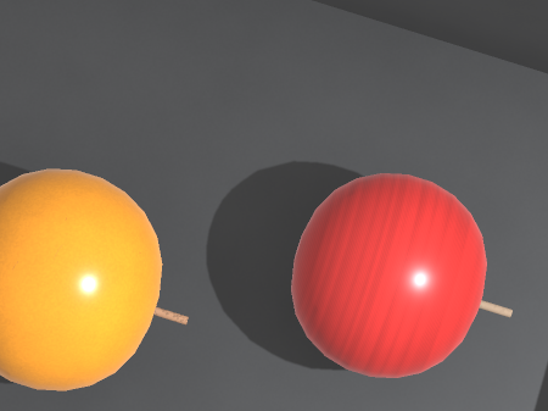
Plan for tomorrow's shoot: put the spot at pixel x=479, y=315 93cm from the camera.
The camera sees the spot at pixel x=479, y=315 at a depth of 80cm.
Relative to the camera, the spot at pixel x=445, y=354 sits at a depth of 76cm.
